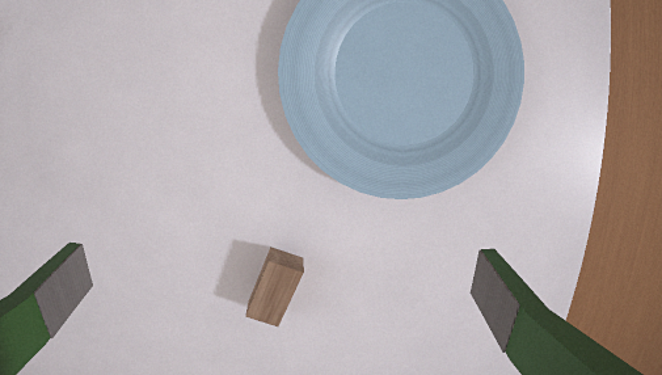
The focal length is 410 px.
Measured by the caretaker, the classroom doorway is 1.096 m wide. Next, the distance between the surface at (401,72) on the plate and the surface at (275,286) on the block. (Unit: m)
0.209 m.
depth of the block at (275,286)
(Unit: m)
0.35 m.
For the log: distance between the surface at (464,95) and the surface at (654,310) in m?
2.076 m.
